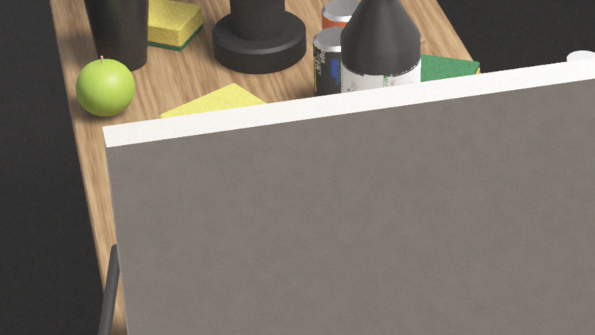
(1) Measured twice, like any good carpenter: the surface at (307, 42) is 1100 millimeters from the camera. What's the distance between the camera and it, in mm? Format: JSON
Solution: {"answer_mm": 1100}
